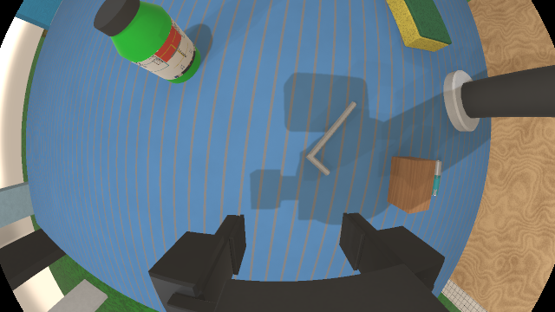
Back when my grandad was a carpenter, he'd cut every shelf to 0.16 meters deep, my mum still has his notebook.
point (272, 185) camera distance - 0.174 meters
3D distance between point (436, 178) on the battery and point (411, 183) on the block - 0.082 meters
